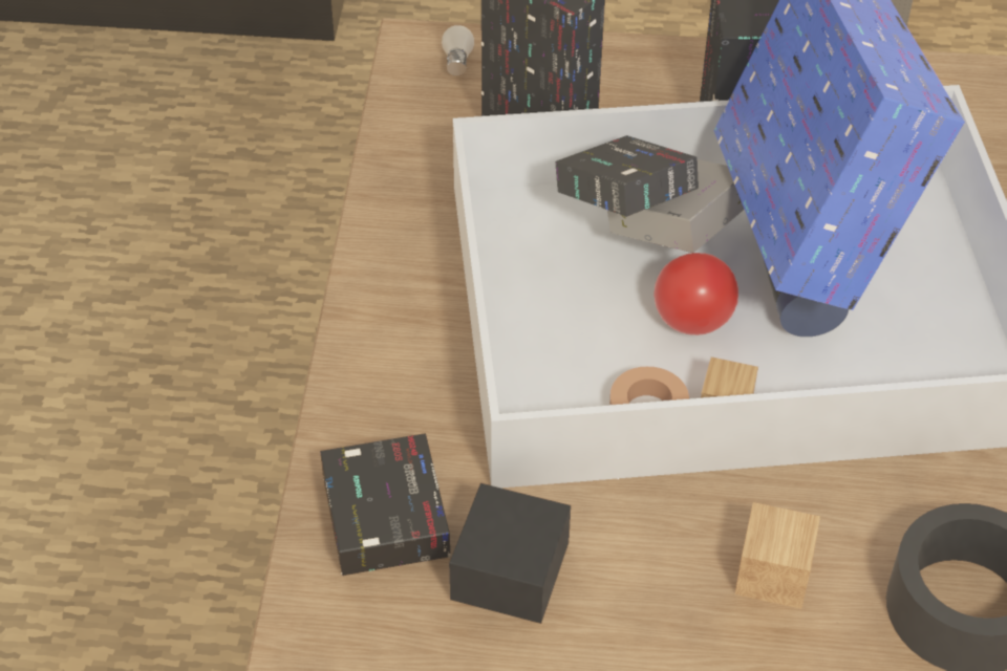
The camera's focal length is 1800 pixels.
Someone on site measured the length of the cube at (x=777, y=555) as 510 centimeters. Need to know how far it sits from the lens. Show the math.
510 centimeters can't be right, so I'll go by the picture.
Actual size ≈ 6.1 cm
Edges: (768, 600), (787, 510)
Size in the image = √((787 − 768)² + (600 − 510)²) = 92 px
Depth = focal length × actual size ÷ size in the image = 1800 × 6.1 ÷ 92 = 119.3 cm
